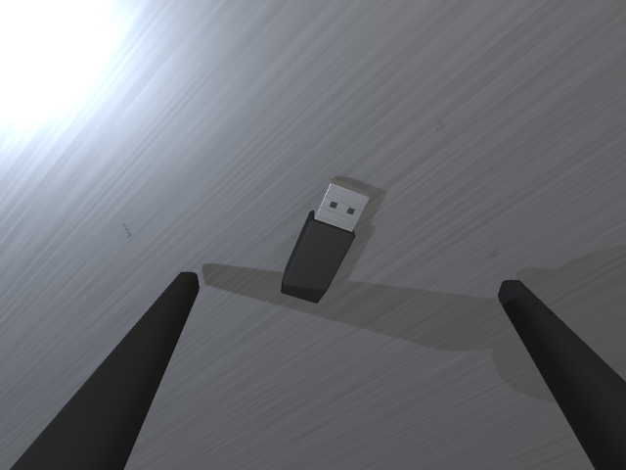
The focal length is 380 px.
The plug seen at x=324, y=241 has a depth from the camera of 11cm.
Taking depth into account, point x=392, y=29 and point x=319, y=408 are 14cm apart.
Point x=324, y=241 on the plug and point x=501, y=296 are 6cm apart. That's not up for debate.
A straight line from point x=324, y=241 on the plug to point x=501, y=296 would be 6cm long.
